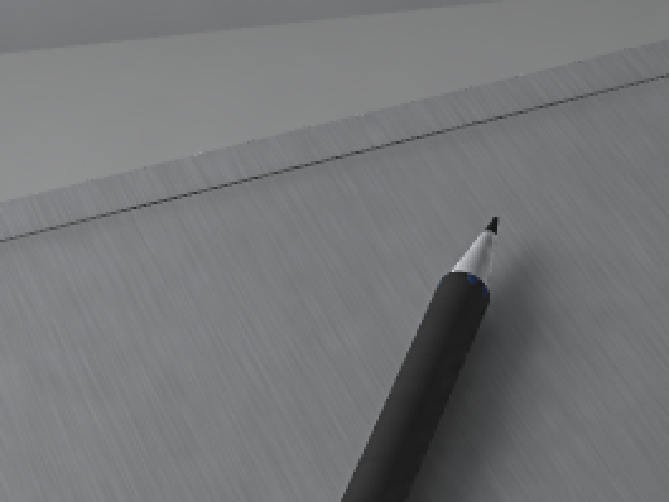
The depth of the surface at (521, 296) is 18.5 in.
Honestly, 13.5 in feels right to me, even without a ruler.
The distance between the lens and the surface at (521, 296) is 18.5 in.
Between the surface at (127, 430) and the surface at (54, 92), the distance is 99.2 in.
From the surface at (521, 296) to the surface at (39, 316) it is 3.4 in.
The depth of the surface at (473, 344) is 18.1 in.
